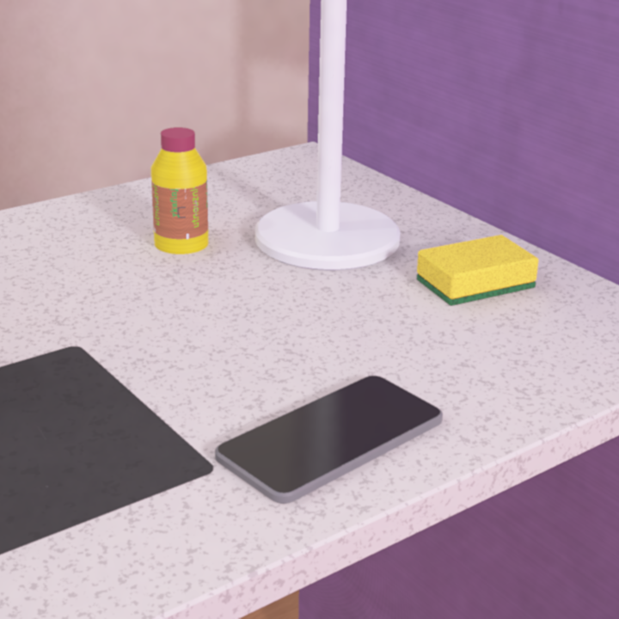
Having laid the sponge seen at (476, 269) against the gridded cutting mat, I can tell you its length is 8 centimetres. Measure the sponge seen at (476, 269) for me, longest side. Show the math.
Real size = 8.0 cm (from the question)
Answer: 8.0 cm
